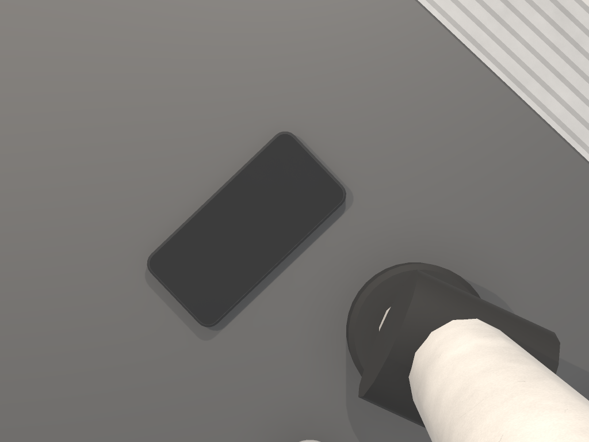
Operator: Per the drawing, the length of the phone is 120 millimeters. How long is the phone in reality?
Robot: 120 millimeters
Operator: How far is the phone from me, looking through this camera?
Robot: Approx. 587 millimeters
